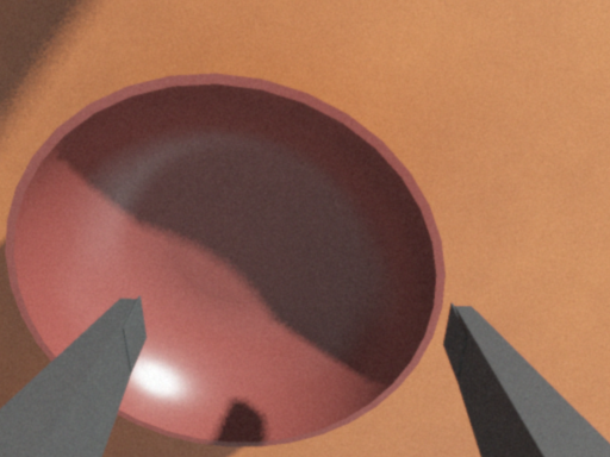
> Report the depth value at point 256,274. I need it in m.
0.216
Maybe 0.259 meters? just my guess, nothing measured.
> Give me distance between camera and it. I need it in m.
0.216
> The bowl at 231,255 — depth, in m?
0.211
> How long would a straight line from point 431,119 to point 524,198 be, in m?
0.051
